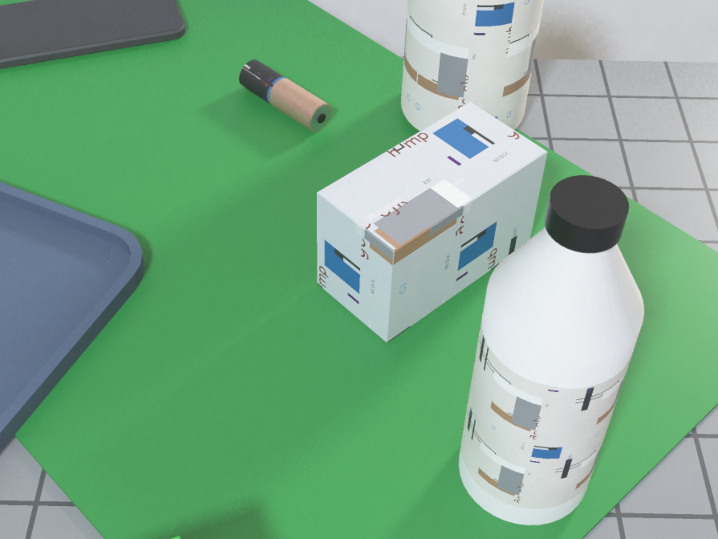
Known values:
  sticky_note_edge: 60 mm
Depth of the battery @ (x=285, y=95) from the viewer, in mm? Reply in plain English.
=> It's 716 mm away.
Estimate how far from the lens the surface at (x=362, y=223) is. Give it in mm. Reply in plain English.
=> It's about 555 mm away.
